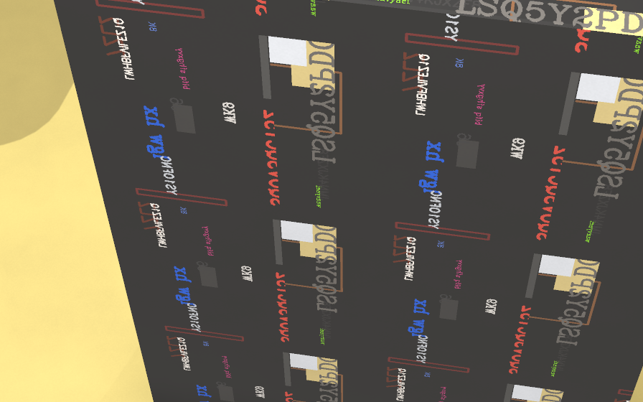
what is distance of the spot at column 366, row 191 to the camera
459 mm.

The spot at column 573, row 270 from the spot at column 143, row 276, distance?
174 mm.

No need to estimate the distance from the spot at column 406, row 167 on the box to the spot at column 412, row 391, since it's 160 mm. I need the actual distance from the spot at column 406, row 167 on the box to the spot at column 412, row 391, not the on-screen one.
160 mm.

